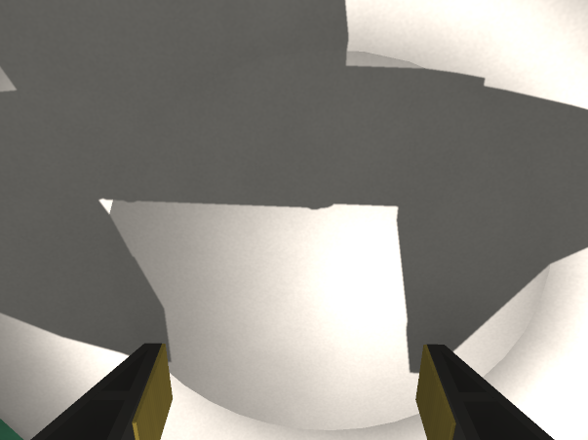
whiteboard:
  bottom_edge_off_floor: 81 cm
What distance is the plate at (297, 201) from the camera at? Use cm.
Roughly 10.7 cm from the viewpoint.
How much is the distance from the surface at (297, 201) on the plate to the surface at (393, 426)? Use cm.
Looks like 7.4 cm.
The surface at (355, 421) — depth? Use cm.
I'd estimate 13.6 cm.
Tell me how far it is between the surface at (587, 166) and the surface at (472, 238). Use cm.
approx 2.7 cm
